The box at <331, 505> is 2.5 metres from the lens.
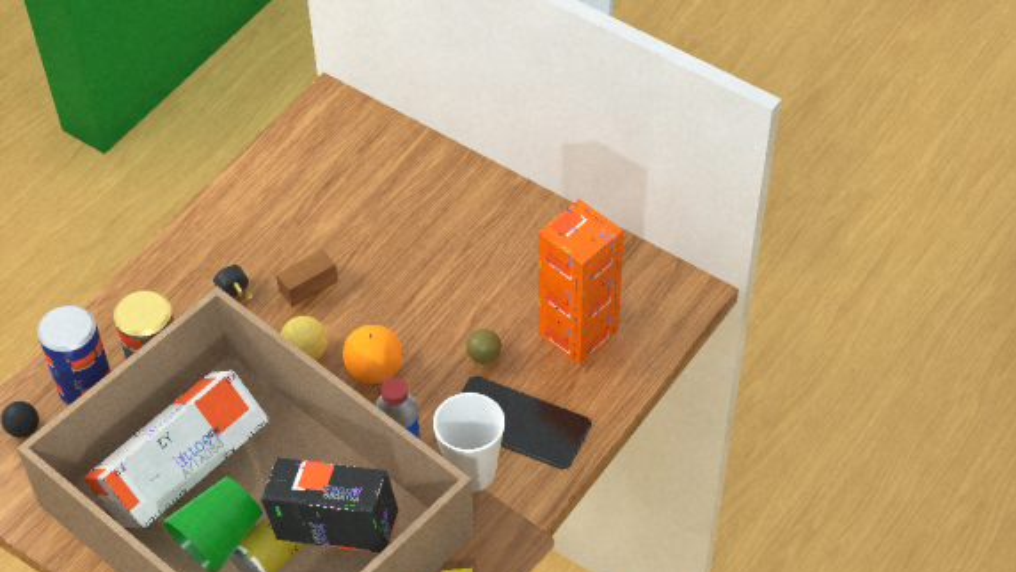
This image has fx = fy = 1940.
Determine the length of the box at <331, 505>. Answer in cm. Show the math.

Distance from the camera: about 250.0 cm, as given
Opposite edges: (263, 496), (396, 513)
Size in the image = sqrt((396 - 263)^2 + (513 - 496)^2) = 134 px
Actual size = distance from the camera * size in the image / focal length = 250.0 * 134 / 1940 = 17.3 cm
